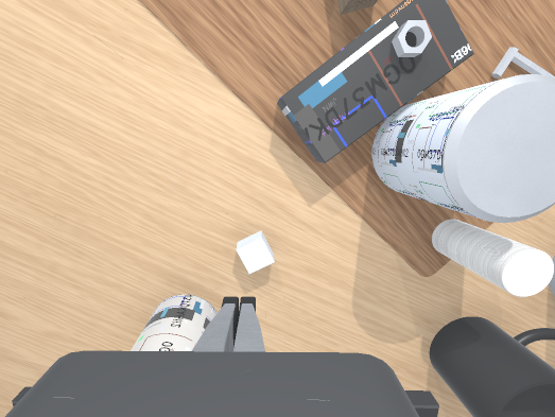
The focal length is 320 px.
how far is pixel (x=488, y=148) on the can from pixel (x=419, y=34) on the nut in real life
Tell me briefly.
Close to 10.2cm.

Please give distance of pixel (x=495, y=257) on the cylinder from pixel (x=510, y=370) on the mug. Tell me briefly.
~9.8cm

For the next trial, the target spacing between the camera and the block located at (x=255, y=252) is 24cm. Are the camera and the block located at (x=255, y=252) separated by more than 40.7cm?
No

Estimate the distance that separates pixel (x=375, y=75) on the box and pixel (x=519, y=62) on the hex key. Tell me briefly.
Estimated: 12.5cm.

